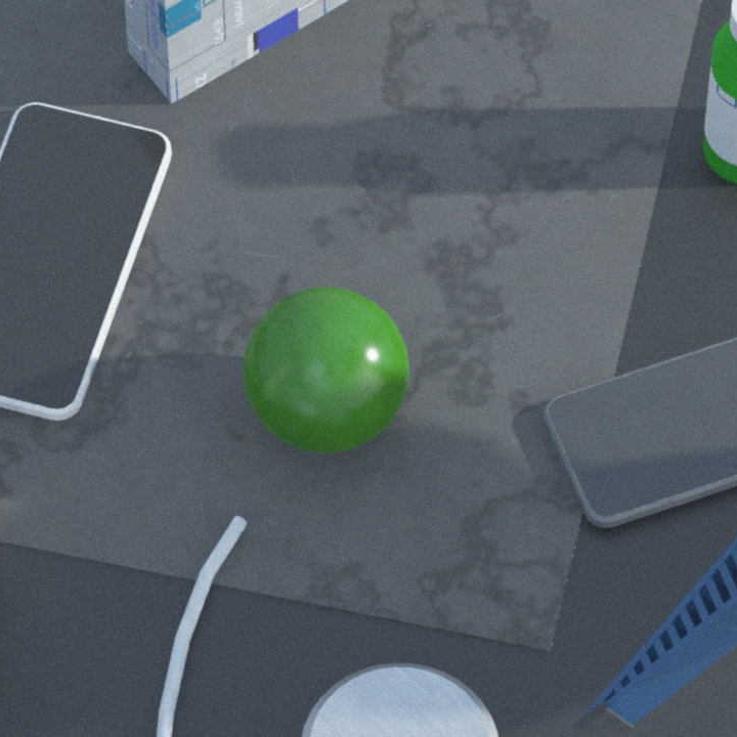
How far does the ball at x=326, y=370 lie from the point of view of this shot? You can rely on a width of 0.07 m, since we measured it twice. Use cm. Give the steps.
Physical span = 7.0 cm (as stated)
Edge pixels: (252, 407), (399, 333)
Span in the image = √((399 - 252)² + (407 - 333)²) = 165 px
Focal length ≈ 5030 px
Distance = focal length · physical span / span in the image = 5030 · 7.0 / 165 = 213.4 cm
